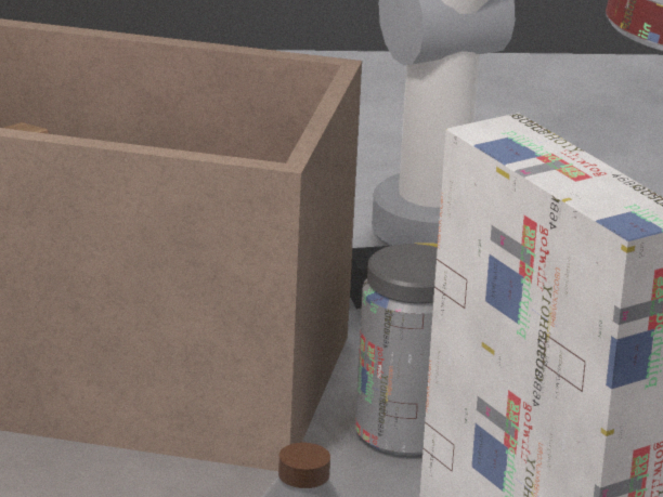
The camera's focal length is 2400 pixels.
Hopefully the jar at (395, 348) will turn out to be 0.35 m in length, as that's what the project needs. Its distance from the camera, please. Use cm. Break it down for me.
Actual size ≈ 14.1 cm
Edge pixels: (387, 451), (401, 244)
Size in pixels = √((401 − 387)² + (451 − 244)²) = 207 px
Depth = focal length × actual size ÷ size in pixels = 2400 × 14.1 ÷ 207 = 163.5 cm
